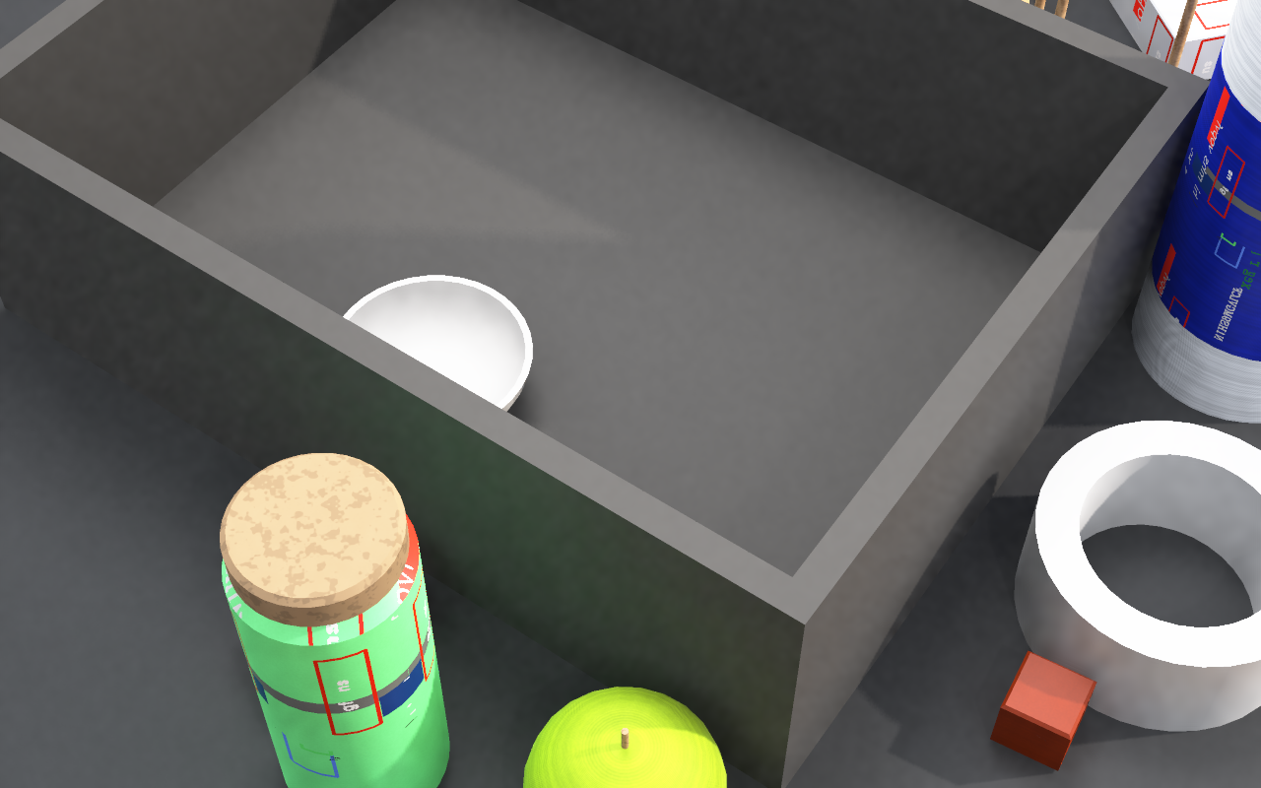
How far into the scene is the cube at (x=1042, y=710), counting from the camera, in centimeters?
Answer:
~67.1 centimeters
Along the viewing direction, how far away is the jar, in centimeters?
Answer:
~56.4 centimeters
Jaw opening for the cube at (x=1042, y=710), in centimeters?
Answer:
~2.7 centimeters
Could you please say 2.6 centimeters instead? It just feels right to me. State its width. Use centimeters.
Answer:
~2.7 centimeters
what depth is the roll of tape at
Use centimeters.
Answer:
~66.6 centimeters
